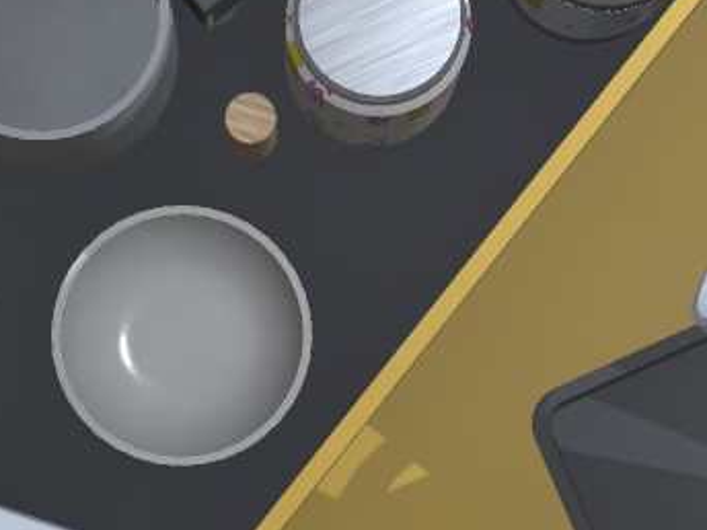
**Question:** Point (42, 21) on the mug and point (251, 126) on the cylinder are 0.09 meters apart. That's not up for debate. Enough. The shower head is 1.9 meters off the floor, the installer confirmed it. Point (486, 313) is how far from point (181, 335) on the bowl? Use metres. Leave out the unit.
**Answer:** 0.09

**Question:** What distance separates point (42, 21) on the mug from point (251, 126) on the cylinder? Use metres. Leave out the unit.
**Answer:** 0.09

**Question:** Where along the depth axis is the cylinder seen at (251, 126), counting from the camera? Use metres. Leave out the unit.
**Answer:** 1.08

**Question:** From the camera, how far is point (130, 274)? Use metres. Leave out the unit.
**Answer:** 1.12

